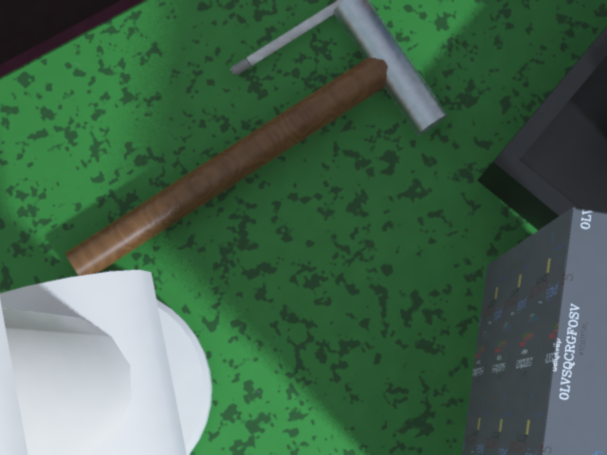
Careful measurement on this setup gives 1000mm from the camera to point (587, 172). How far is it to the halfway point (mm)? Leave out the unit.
500
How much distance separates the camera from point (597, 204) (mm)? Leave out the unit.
997
